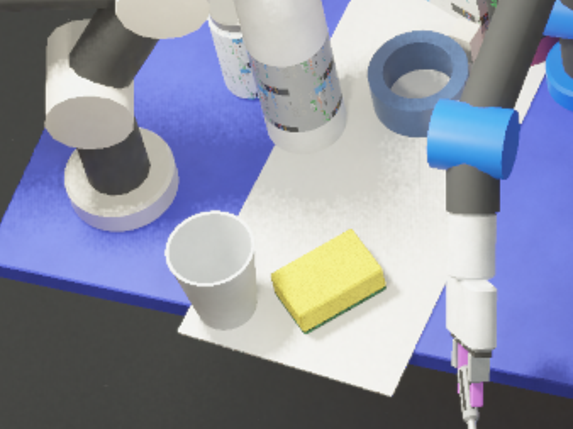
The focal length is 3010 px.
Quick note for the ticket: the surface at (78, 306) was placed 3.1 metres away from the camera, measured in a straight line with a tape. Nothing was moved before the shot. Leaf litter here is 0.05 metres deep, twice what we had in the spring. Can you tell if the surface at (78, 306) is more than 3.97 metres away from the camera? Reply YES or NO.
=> NO.
